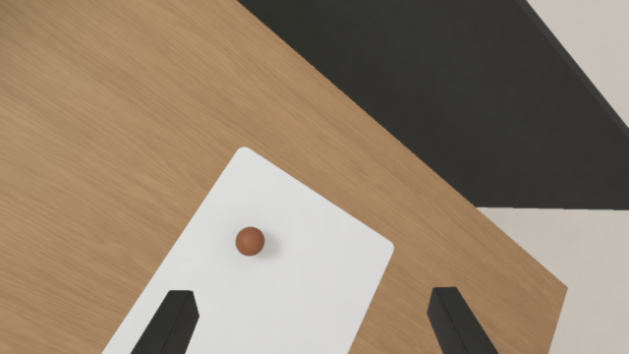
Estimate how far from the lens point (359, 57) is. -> 73.7 centimetres
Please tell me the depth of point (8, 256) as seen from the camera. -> 32.7 centimetres
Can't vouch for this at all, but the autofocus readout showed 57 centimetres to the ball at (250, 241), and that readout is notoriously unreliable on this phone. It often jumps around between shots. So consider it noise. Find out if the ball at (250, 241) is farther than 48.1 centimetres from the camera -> no
